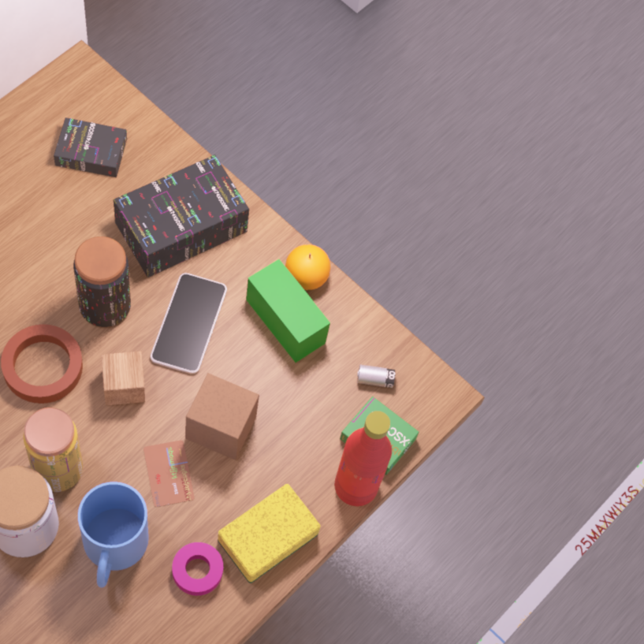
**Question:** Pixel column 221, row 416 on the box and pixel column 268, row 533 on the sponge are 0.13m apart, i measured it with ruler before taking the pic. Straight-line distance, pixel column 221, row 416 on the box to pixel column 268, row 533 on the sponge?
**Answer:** 0.13m

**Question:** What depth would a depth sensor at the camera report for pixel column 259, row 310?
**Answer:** Around 1.59m

